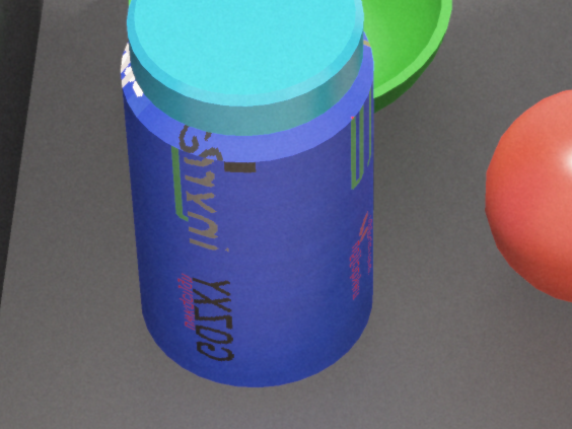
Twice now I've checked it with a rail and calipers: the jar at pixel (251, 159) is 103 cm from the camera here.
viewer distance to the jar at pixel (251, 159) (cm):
103
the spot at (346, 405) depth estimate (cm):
113
